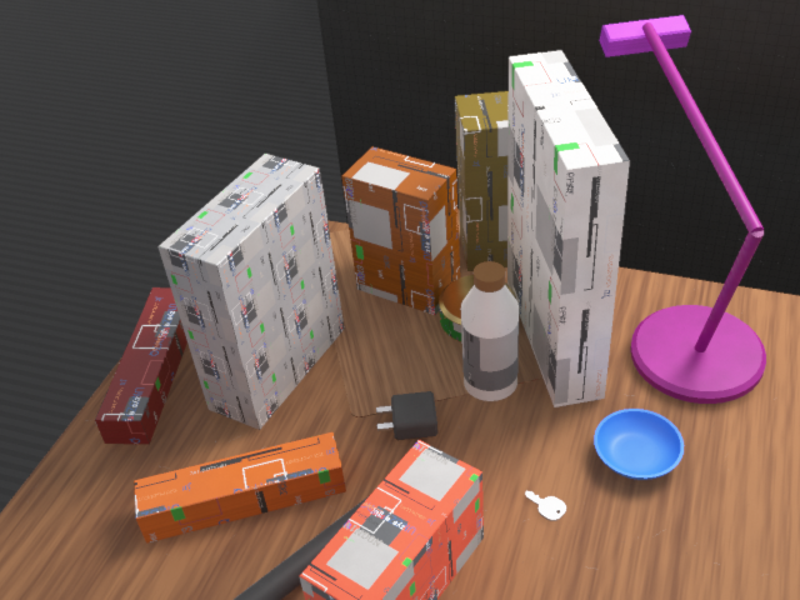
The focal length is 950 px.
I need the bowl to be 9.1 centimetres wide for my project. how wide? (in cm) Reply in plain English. The bowl measures 8.3 centimetres across.
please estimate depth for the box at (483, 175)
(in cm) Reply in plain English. Along the camera's viewing axis, the box at (483, 175) is 103.3 centimetres out.
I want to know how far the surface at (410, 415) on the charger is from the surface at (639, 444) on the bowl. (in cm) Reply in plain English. Measured point to point, the surface at (410, 415) on the charger and the surface at (639, 444) on the bowl are 22.3 centimetres apart.
